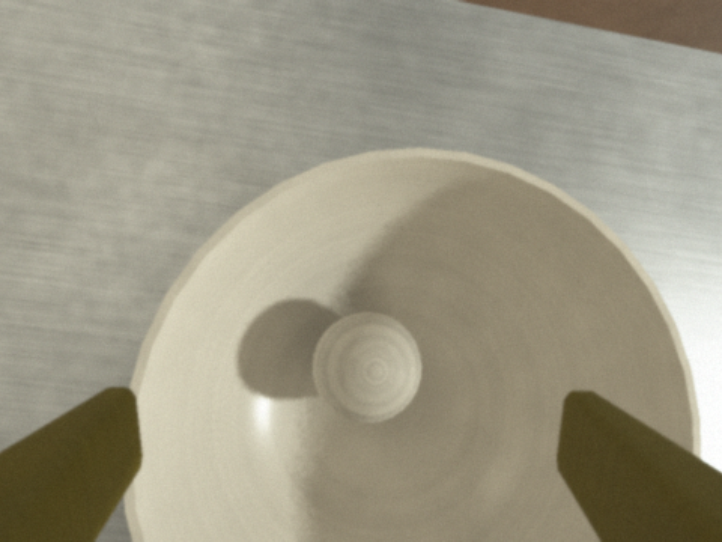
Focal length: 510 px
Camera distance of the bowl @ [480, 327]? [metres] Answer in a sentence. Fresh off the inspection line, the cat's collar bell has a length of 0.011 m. Seen from the camera, the bowl @ [480, 327] lies at a depth of 0.23 m.
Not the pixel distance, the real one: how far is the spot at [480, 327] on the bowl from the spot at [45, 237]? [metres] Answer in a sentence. The distance from the spot at [480, 327] on the bowl to the spot at [45, 237] is 0.192 m.
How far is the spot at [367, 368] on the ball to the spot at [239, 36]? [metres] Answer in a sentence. The distance from the spot at [367, 368] on the ball to the spot at [239, 36] is 0.165 m.
